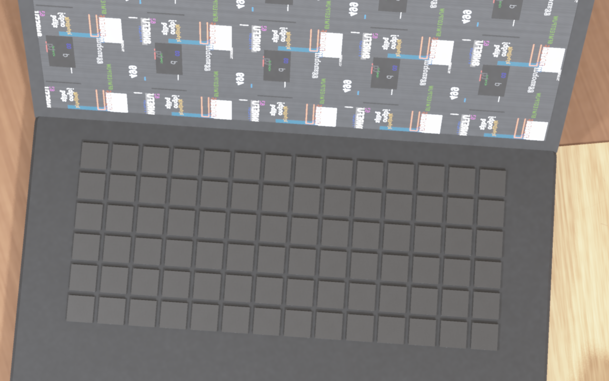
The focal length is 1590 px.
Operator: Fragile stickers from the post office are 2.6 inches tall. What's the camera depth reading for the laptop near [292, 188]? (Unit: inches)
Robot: 38.8 inches
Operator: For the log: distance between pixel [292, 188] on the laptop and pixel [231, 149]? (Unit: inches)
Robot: 1.8 inches
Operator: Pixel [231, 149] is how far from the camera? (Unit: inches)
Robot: 38.9 inches
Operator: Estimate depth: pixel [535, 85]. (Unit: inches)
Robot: 37.1 inches
